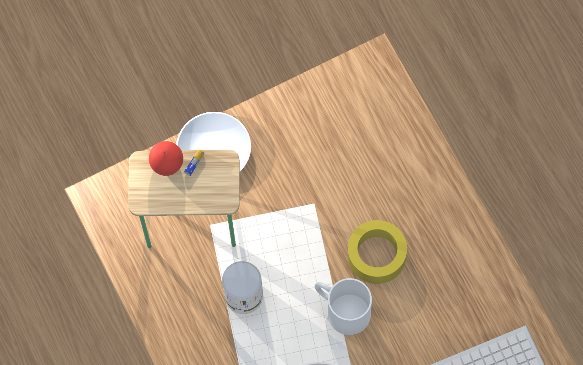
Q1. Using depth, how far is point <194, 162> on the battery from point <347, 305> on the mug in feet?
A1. 1.4

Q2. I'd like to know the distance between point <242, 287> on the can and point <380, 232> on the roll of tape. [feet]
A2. 1

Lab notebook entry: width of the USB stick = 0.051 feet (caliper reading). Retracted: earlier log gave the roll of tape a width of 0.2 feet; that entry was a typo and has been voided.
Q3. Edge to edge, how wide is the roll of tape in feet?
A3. 0.4

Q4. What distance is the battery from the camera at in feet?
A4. 12.9

